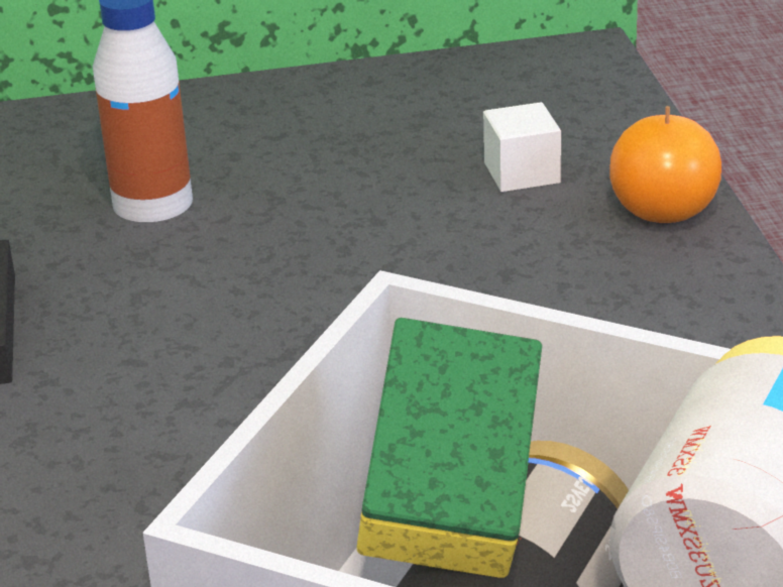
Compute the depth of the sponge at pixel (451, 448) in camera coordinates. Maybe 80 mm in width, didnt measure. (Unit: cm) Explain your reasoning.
True size ≈ 6.0 cm
Endpoints: (375, 435), (528, 460)
Apparent size = √((528 - 375)² + (460 - 435)²) = 155 px
Focal length ≈ 1990 px
Distance = focal length × true size / apparent size = 1990 × 6.0 / 155 = 77.0 cm
